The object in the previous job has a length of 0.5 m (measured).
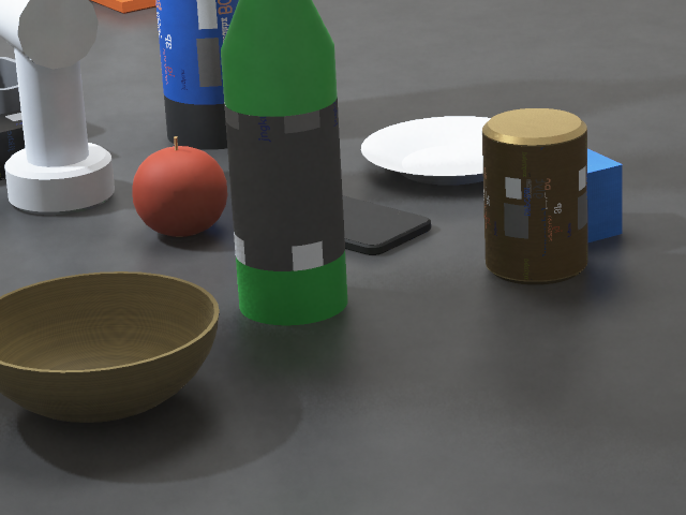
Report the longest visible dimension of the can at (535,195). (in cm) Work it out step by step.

Distance from the camera ≈ 150.5 cm
Edge pixels: (534, 108), (536, 284)
Size in the image = sqrt((536 - 534)^2 + (284 - 108)^2) = 176 px
Focal length ≈ 2120 px
Real size = distance from the camera * size in the image / focal length = 150.5 * 176 / 2120 = 12.5 cm
